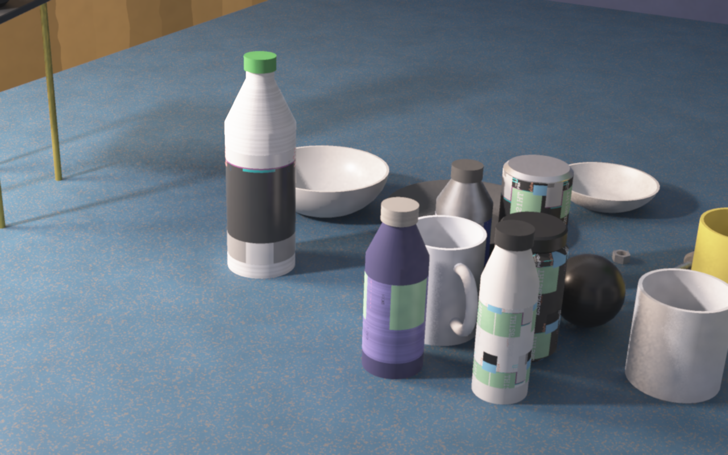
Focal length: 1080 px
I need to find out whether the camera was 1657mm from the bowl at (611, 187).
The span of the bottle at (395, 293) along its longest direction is 152mm.
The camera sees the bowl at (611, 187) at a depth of 1281mm.
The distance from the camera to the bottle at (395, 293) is 858mm.
